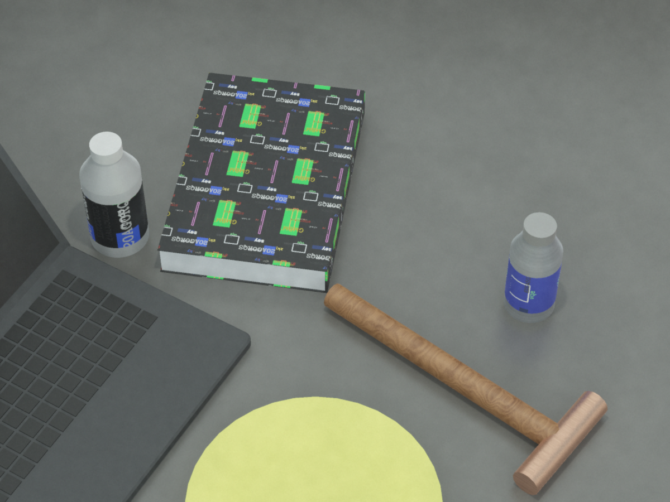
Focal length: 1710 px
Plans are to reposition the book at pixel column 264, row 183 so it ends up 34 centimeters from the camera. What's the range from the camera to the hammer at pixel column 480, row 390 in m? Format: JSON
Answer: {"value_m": 1.55}
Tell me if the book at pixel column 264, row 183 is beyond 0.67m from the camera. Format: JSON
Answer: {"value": true}
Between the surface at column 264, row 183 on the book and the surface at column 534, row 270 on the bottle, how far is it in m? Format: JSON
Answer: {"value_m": 0.29}
